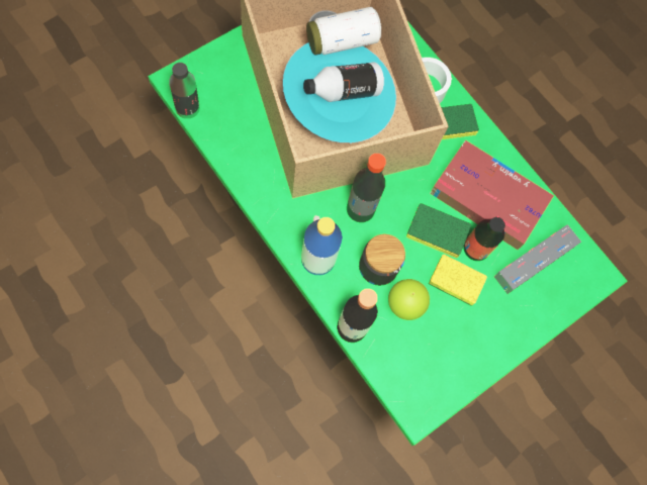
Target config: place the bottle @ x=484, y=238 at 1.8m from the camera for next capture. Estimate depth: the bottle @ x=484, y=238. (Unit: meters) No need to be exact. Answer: 1.4
